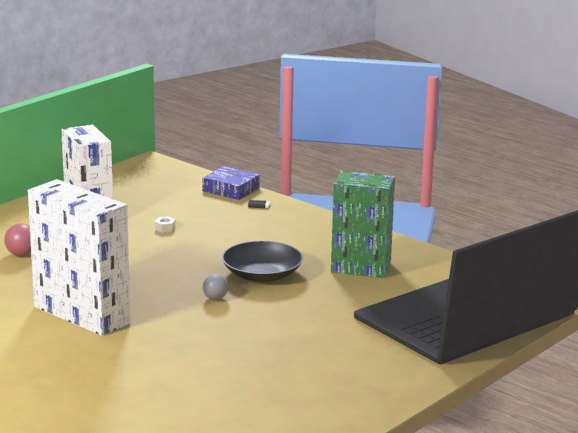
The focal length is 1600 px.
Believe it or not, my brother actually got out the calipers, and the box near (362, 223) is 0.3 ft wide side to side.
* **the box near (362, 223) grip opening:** 0.3 ft.
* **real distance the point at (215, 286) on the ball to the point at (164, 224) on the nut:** 0.9 ft.
